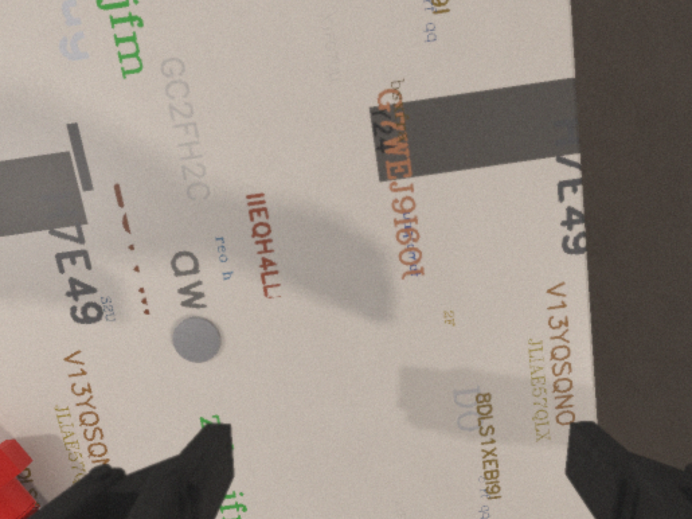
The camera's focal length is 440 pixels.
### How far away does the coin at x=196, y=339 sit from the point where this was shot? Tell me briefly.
19 cm from the camera.

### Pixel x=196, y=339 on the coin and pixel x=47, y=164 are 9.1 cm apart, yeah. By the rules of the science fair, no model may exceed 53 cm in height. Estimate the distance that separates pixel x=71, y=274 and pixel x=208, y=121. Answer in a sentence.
It comes to 8.6 cm.

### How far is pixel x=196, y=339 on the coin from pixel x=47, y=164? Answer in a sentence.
I get 9.1 cm.

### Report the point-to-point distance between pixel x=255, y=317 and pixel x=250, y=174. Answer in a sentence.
I get 6 cm.

